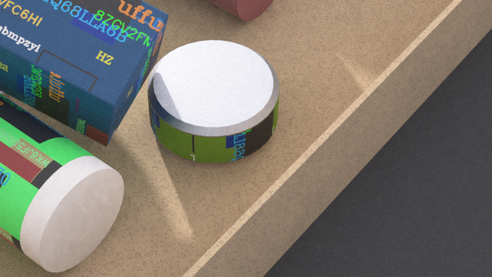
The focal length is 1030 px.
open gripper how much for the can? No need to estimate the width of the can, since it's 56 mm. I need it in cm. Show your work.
True size = 5.6 cm (given)
Answer: 5.6 cm
